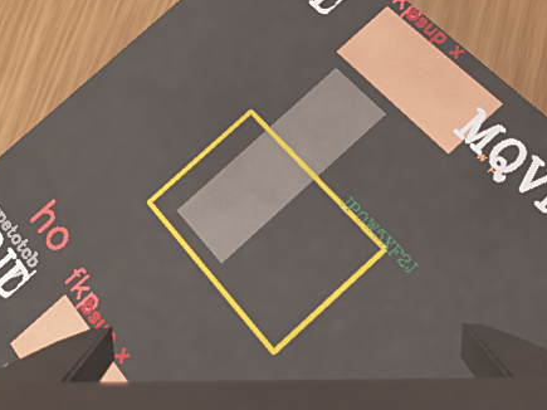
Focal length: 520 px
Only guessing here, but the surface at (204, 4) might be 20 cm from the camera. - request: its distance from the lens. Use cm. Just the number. 21
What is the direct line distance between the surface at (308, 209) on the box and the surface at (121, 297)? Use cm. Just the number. 7
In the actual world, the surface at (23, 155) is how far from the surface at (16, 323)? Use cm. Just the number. 7
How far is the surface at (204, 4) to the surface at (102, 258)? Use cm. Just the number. 11
